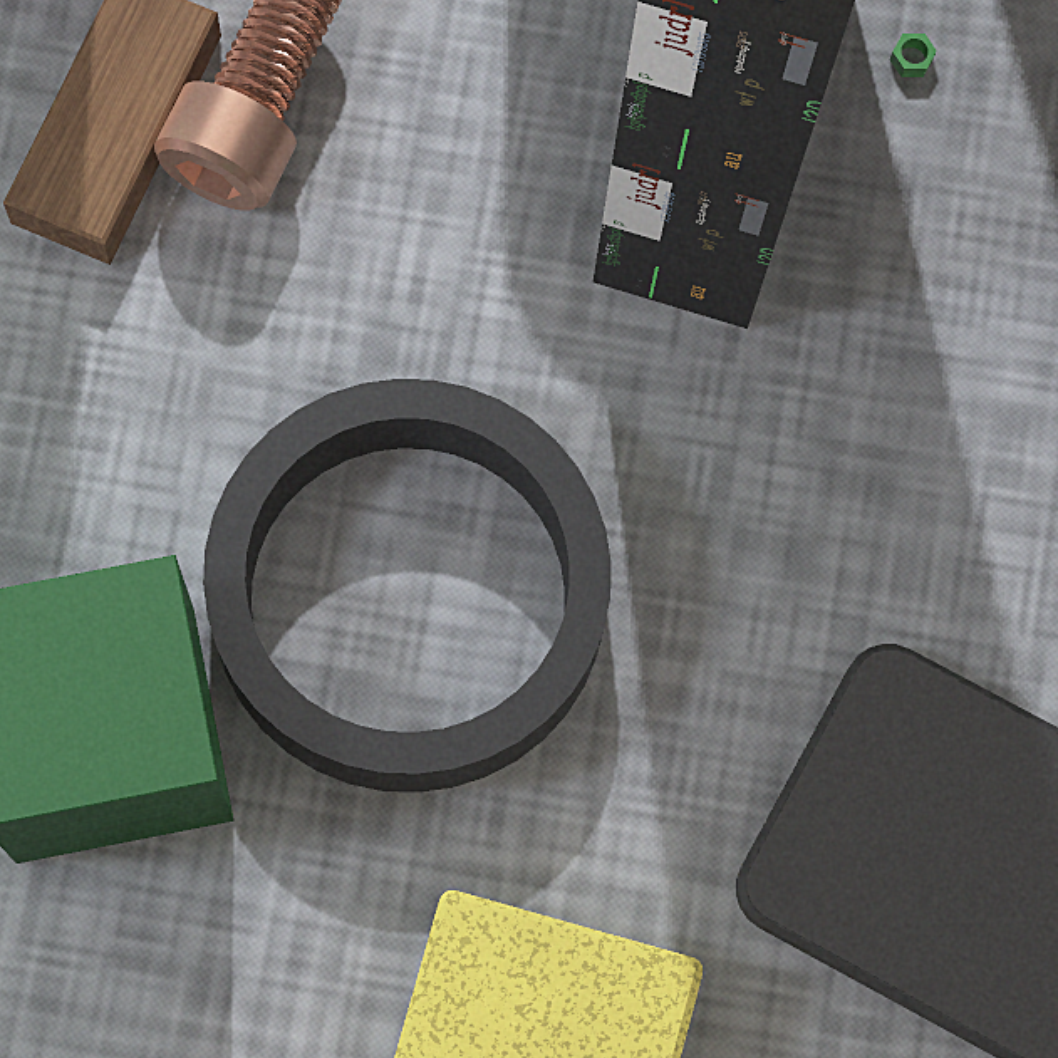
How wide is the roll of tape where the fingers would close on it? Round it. approx. 10 centimeters
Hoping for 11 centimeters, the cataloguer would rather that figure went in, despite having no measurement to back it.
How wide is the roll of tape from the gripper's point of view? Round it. approx. 10 centimeters
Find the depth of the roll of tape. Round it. approx. 67 centimeters
